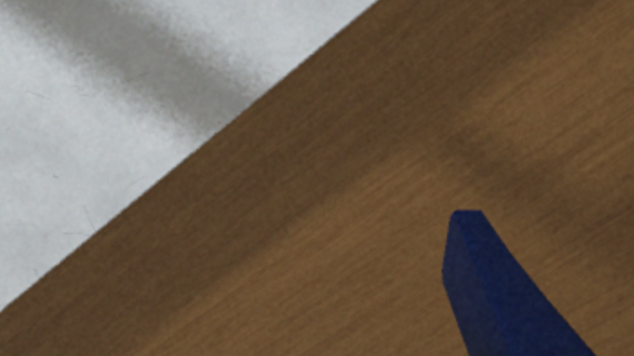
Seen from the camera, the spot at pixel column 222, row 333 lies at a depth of 1.51 m.
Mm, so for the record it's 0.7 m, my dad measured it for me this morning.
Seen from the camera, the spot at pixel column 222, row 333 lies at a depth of 0.7 m.
